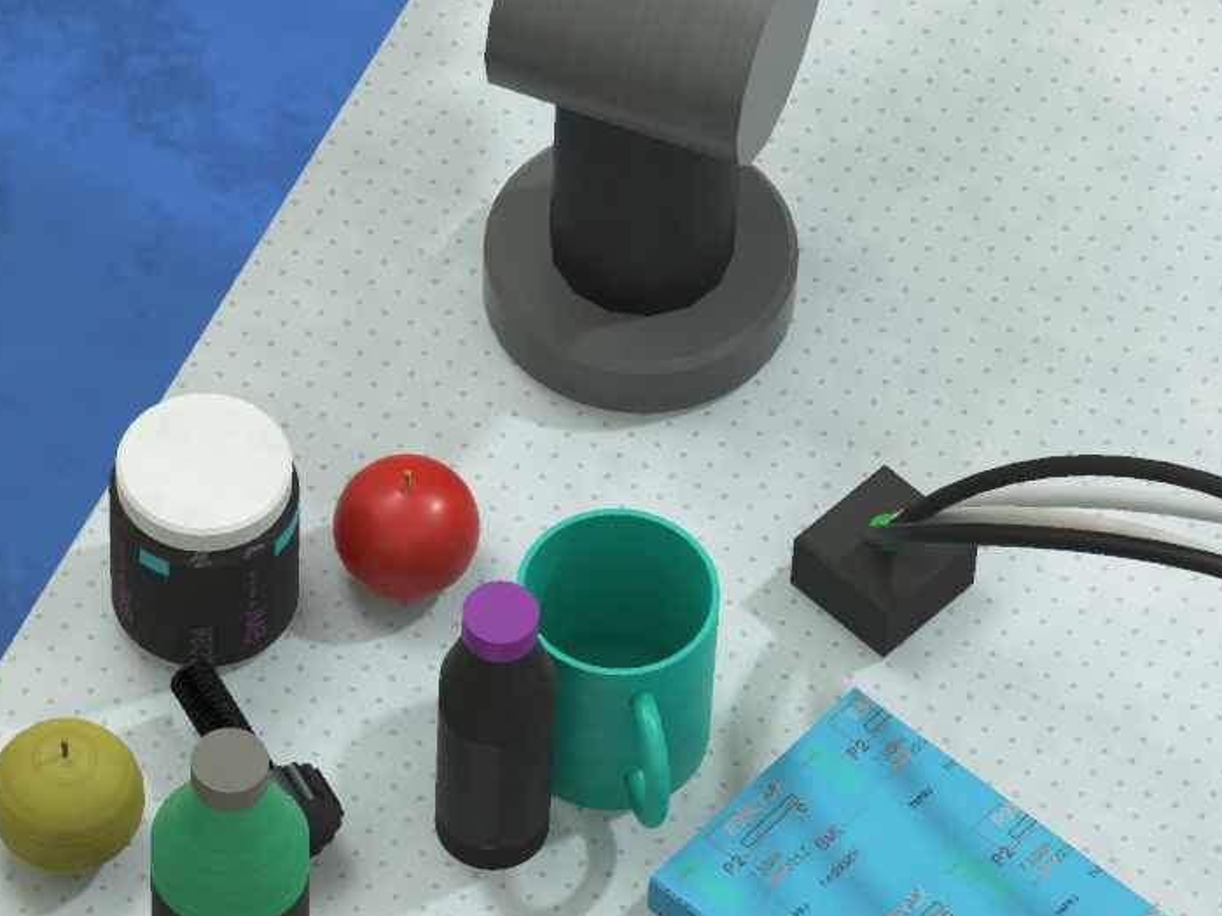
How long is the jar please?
about 11 cm
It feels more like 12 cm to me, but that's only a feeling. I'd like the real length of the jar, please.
about 11 cm
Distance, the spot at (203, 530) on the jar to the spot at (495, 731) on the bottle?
about 15 cm
